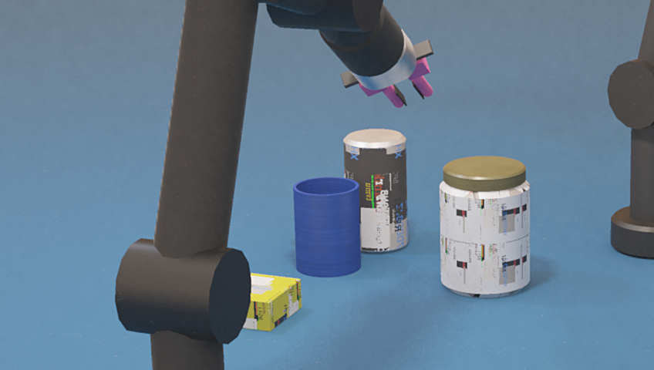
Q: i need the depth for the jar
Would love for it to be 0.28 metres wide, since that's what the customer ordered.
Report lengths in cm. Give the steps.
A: Physical span ≈ 8.7 cm
Edges: (440, 226), (529, 226)
Span in the image = 529 - 440 = 89 px
Focal length ≈ 1800 px
Distance from the camera = focal length × physical span / span in the image = 1800 × 8.7 / 89 = 176.0 cm
